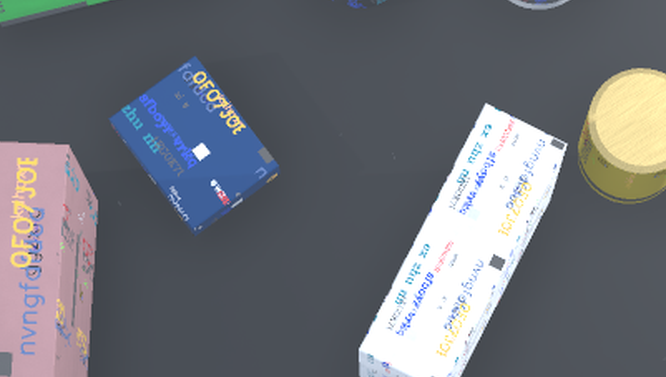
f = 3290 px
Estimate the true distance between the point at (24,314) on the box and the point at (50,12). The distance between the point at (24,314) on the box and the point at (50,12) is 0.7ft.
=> 0.7ft.
